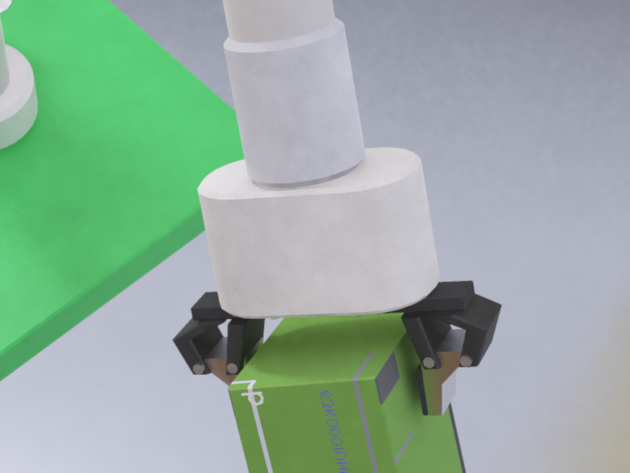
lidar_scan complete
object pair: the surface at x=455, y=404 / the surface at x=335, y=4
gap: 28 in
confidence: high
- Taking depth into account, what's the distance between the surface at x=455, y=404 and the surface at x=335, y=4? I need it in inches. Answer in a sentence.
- The surface at x=455, y=404 and the surface at x=335, y=4 are 28 in apart.
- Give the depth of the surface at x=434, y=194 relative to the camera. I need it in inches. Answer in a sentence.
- The z-distance from the camera to the surface at x=434, y=194 is 115.7 in.
